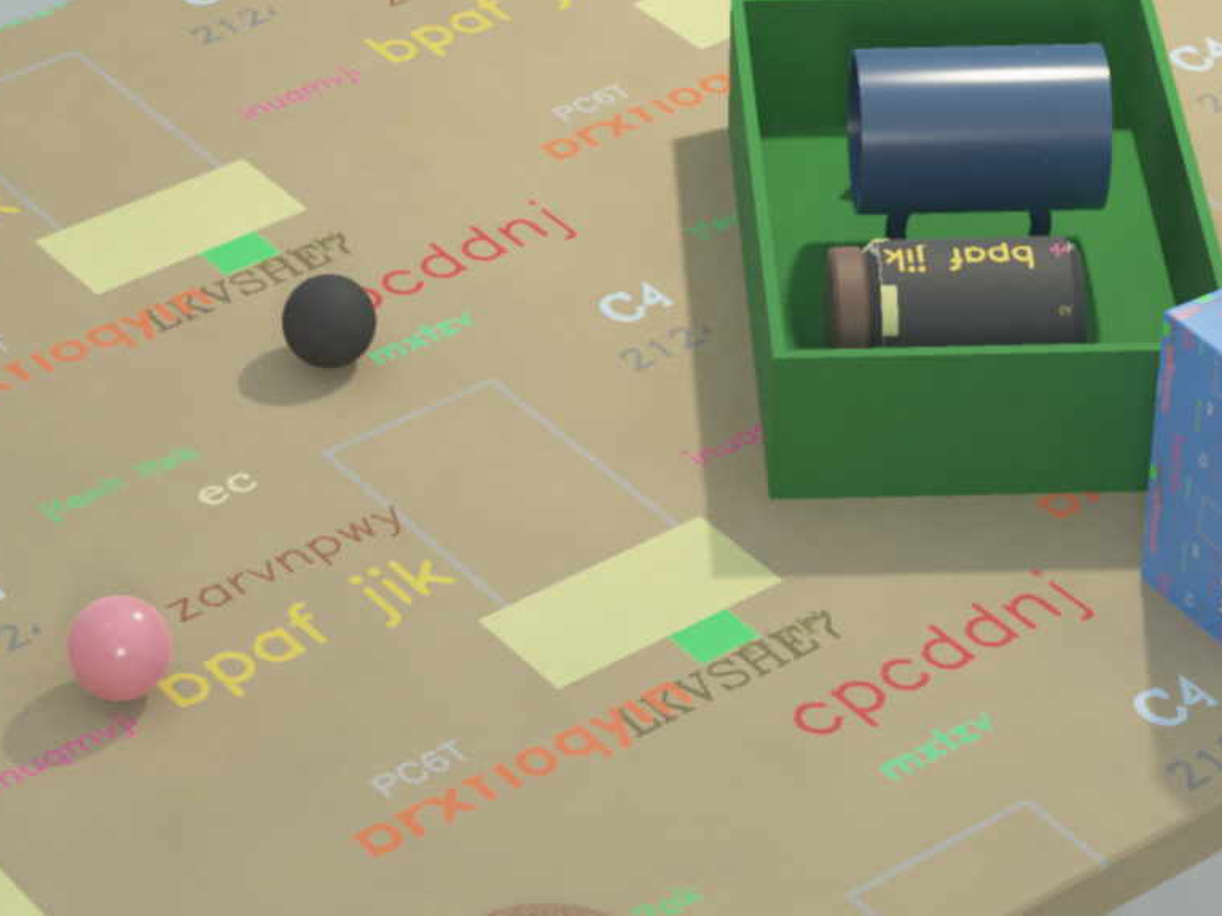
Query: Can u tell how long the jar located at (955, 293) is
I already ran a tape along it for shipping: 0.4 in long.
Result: About 0.4 feet, going by the photo. Is 0.4 in a typo?
